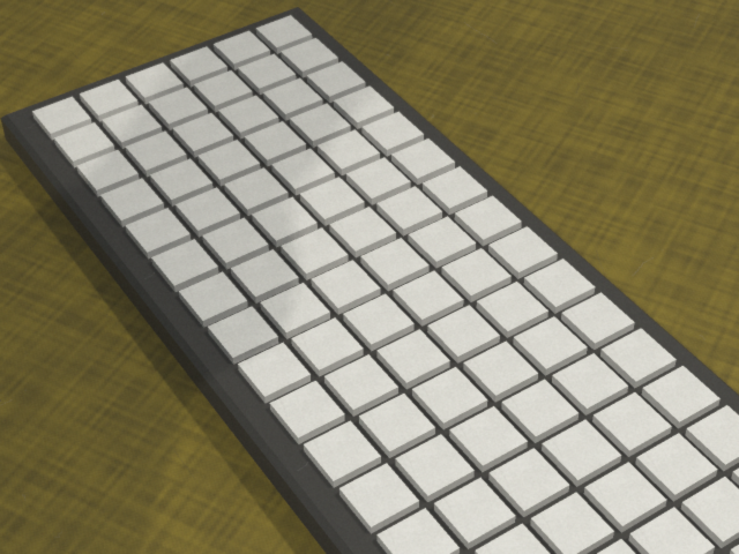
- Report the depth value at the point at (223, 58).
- around 55.5 centimetres
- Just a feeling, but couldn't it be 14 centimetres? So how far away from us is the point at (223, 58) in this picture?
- around 55.5 centimetres
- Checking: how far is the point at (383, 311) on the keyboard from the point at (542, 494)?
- around 8.4 centimetres
